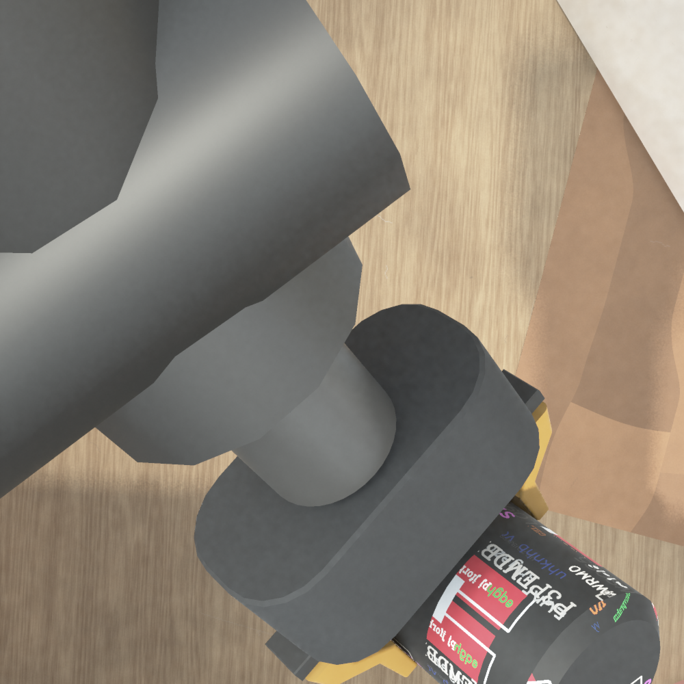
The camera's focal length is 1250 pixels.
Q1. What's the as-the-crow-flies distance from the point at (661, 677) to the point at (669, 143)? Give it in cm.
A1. Approximately 28.6 centimetres.

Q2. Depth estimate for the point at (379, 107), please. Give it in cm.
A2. Somewhere near 68 centimetres.

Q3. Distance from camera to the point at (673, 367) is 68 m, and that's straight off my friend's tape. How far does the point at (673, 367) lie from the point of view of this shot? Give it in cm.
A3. It looks closer to 68 centimetres, so I'd double-check that 68 m.

